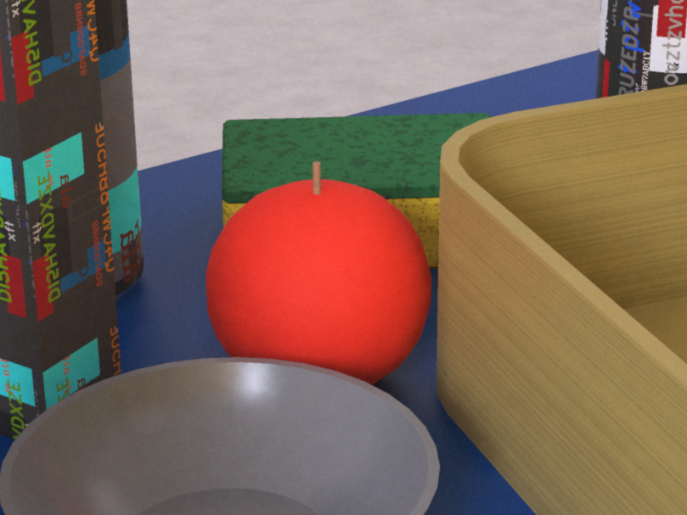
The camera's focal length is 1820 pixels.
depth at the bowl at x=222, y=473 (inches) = 21.3
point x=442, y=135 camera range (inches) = 27.6
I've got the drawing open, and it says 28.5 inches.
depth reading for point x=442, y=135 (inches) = 28.5
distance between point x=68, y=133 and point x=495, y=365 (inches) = 5.8
